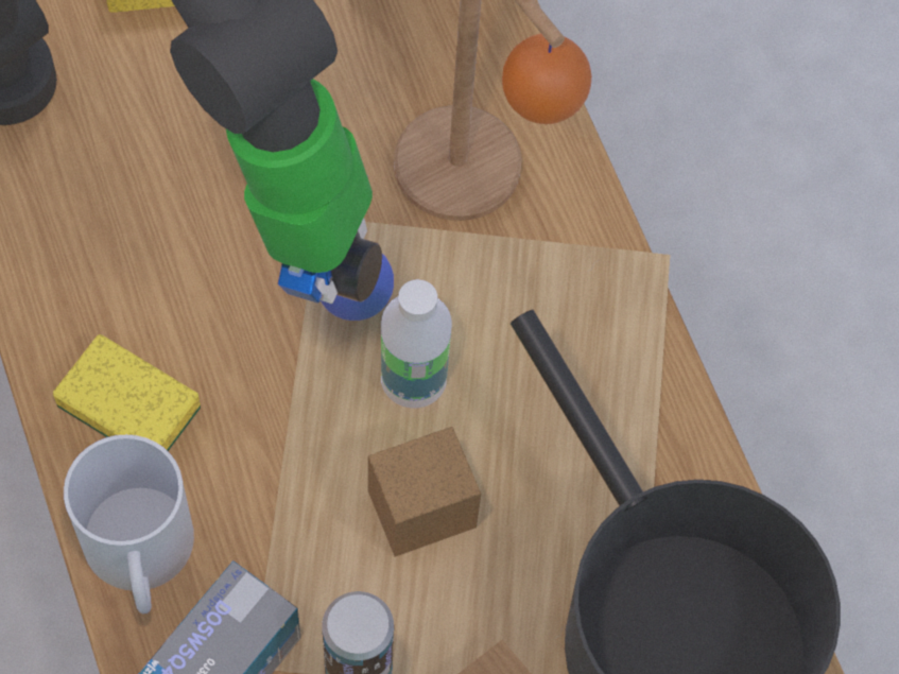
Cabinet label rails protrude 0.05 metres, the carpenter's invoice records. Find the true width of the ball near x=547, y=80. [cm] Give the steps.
Depth ≈ 147.7 cm
Edge pixels: (502, 79), (591, 79)
Size in the image = 591 − 502 = 89 px
Focal length ≈ 2020 px
Real size = depth × size in the image / focal length = 147.7 × 89 / 2020 = 6.5 cm
